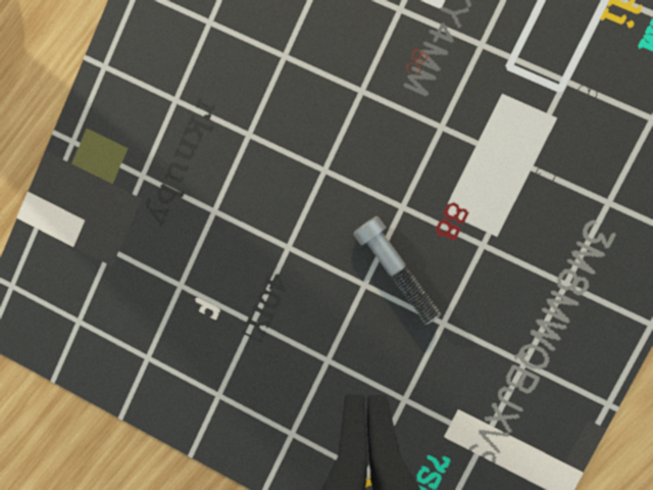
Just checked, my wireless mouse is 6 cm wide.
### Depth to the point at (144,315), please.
22.2 cm

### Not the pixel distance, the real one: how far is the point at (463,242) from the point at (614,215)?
5.9 cm

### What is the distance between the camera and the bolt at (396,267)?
19.8 cm

